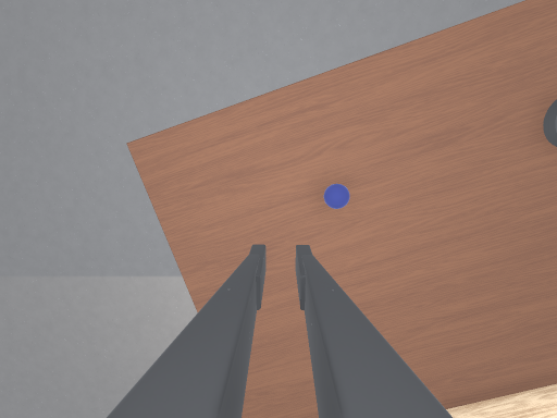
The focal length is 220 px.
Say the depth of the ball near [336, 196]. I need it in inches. About 14.2 inches
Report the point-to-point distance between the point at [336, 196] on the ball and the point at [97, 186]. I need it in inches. About 59.4 inches
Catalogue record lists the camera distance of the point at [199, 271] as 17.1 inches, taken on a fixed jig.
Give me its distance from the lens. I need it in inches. 17.1 inches
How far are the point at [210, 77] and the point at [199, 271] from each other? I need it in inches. About 45.2 inches
